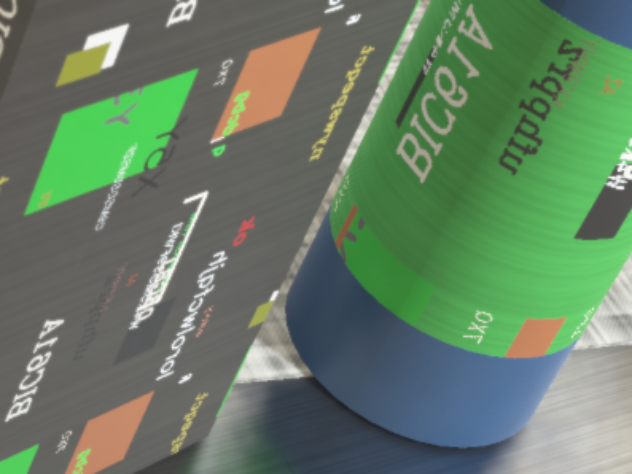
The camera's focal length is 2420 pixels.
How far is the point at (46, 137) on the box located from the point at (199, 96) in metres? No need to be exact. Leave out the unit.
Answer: 0.05
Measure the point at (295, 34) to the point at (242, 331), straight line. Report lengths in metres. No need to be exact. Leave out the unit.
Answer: 0.13
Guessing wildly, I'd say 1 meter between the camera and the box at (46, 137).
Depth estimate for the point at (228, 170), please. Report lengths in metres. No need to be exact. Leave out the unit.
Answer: 0.6
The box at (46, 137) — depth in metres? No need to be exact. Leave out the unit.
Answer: 0.53
